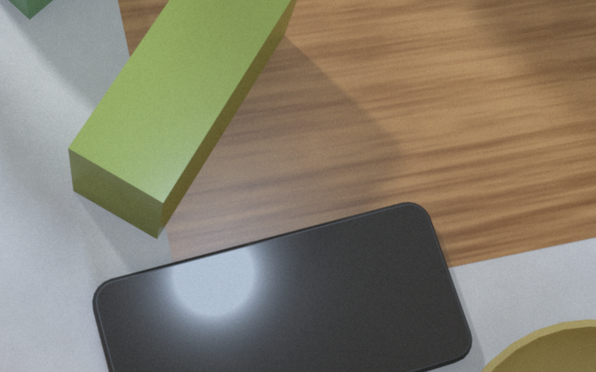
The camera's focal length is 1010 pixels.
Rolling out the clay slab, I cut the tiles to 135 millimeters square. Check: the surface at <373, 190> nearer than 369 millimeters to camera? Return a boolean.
False
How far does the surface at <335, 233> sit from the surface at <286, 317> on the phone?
approx 43 millimeters
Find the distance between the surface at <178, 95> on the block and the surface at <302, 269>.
The distance is about 92 millimeters.
